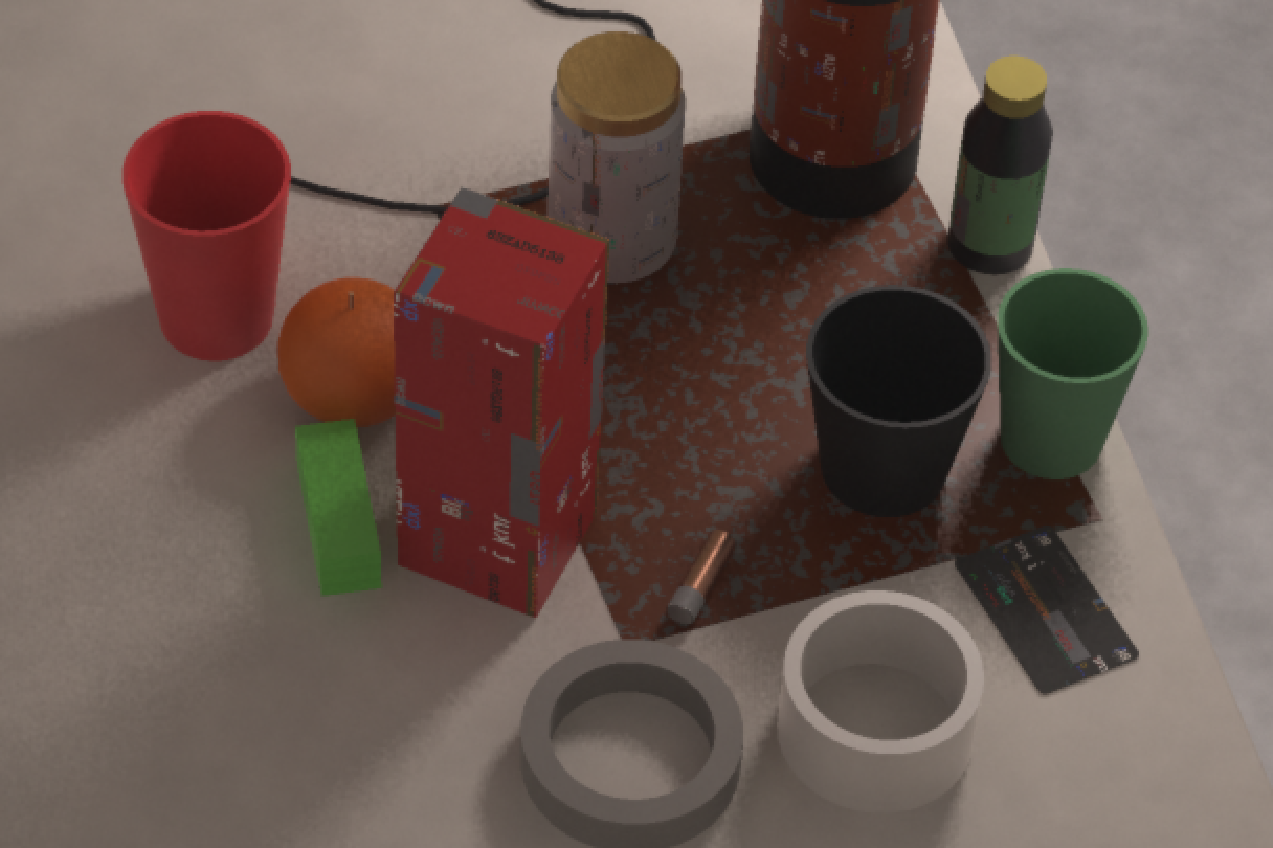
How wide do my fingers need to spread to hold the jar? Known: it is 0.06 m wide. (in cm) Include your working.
True span ≈ 6.0 cm (given)
No estimate is needed, so the answer is 6.0 cm.
